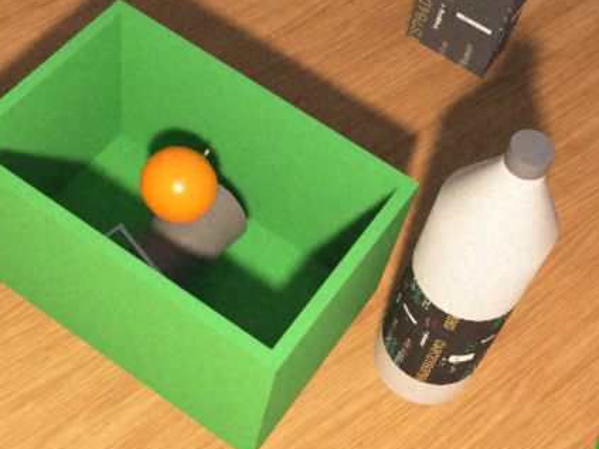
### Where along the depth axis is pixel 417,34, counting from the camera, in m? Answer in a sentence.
Seen from the camera, pixel 417,34 lies at a depth of 1.142 metres.

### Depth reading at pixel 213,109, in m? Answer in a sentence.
The distance between the lens and pixel 213,109 is 0.908 metres.

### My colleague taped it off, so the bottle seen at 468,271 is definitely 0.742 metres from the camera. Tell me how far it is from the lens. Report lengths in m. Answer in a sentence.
The scene depth at the bottle seen at 468,271 is 0.742 metres.

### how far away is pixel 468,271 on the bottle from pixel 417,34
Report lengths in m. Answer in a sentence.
The segment joining pixel 468,271 on the bottle and pixel 417,34 has a length of 0.465 metres.

